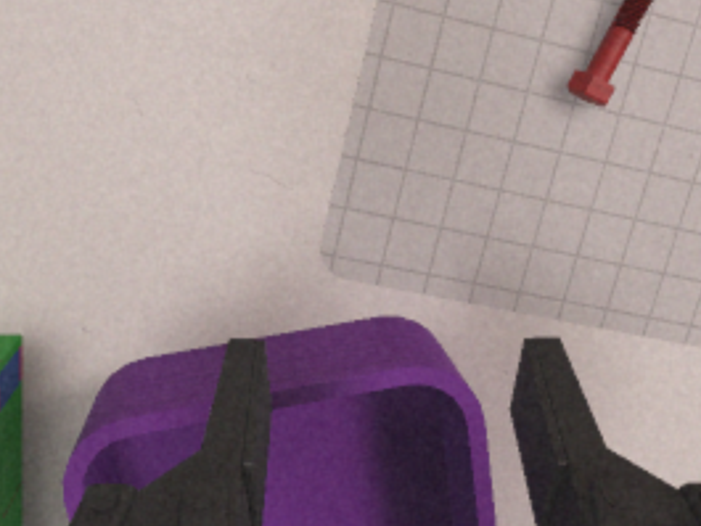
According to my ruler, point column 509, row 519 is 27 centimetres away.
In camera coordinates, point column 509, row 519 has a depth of 27 centimetres.
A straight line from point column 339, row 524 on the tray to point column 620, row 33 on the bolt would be 18 centimetres long.
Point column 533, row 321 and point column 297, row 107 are 10.4 centimetres apart.
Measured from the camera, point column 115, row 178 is 22 centimetres away.
